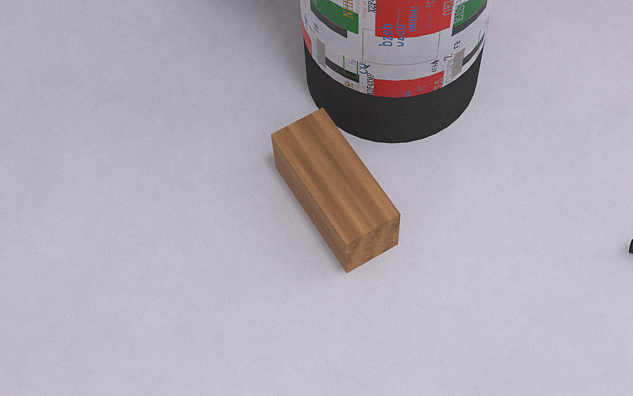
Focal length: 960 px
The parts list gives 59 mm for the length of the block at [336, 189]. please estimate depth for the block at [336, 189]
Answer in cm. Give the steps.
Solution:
Physical span = 5.9 cm (as stated)
Edge pixels: (292, 123), (380, 254)
Span in pixels = sqrt((380 - 292)^2 + (254 - 123)^2) = 158 px
Depth = focal length * physical span / span in pixels = 960 * 5.9 / 158 = 35.8 cm
